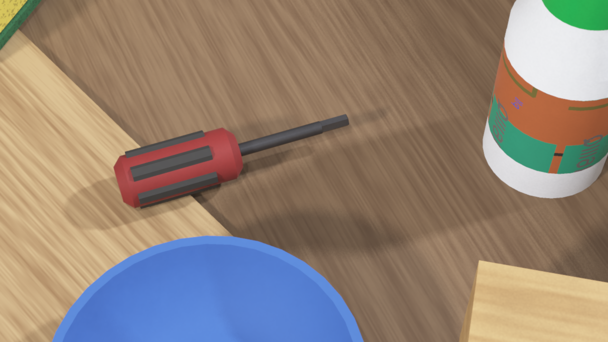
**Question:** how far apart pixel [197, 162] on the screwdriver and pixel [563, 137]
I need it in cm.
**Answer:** roughly 12 centimeters

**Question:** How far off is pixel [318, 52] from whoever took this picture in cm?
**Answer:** roughly 41.6 centimeters

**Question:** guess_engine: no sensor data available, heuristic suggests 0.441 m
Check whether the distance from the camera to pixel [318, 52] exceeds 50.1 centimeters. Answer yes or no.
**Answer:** no

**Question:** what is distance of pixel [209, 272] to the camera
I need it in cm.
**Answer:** roughly 33.9 centimeters

